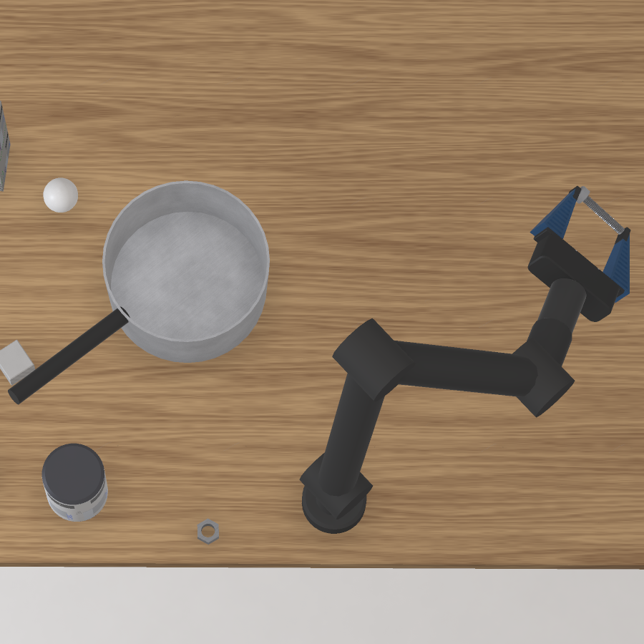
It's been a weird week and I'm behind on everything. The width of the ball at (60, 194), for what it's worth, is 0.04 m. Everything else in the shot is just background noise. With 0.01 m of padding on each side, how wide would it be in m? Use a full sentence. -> That would be 0.06 m.
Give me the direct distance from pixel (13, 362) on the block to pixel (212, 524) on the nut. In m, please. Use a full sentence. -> Measured in 3D, the distance from pixel (13, 362) on the block to pixel (212, 524) on the nut is 0.3 m.
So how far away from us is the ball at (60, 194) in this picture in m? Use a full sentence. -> The ball at (60, 194) has a depth from the camera of 4.14 m.
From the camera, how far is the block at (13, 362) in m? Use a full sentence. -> The depth of the block at (13, 362) is 4.1 m.
